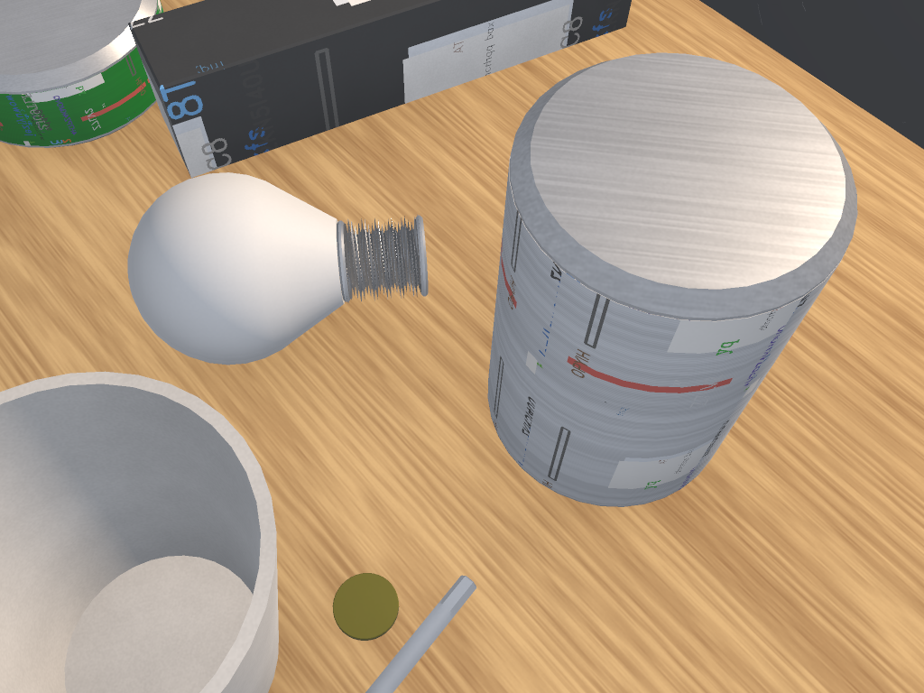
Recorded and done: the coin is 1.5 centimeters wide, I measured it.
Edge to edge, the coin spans 1.5 centimeters.
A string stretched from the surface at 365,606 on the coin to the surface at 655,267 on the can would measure 10.9 centimeters.
